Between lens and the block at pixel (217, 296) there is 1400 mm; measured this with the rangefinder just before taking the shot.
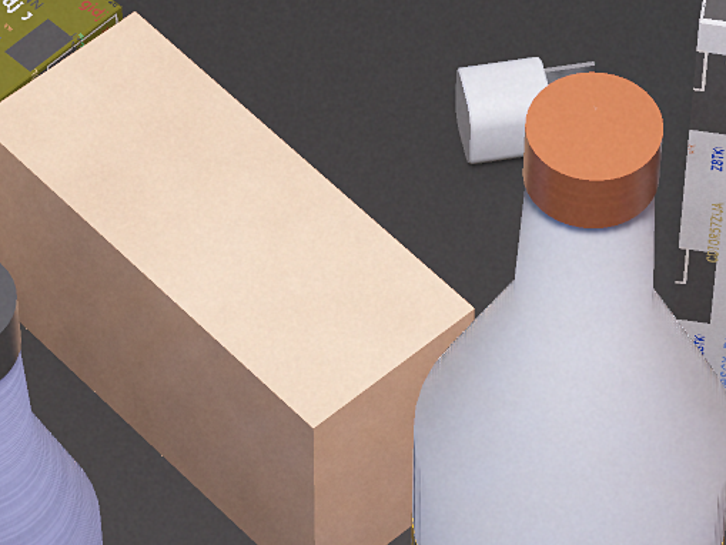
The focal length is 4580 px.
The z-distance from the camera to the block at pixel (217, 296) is 1400 mm.
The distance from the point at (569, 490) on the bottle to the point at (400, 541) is 273 mm.
